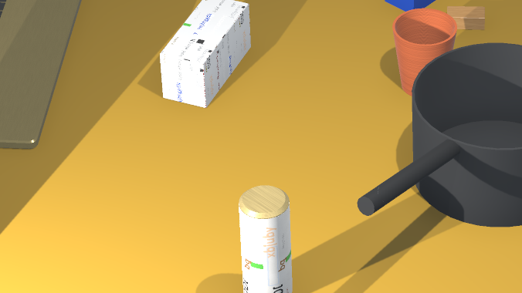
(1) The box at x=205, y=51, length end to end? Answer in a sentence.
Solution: I make the box at x=205, y=51 about 0.15 m.
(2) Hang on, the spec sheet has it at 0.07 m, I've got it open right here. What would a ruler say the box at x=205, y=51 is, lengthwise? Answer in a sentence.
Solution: It's 0.07 m long.
